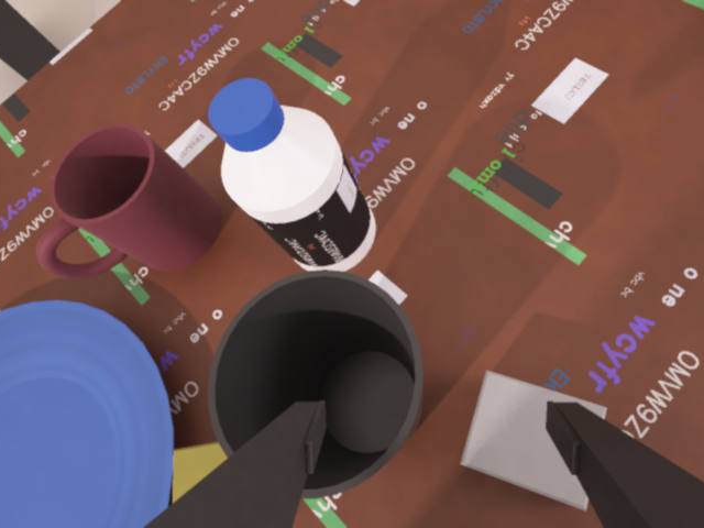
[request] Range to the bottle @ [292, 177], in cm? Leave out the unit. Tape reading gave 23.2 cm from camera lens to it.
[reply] 23.2
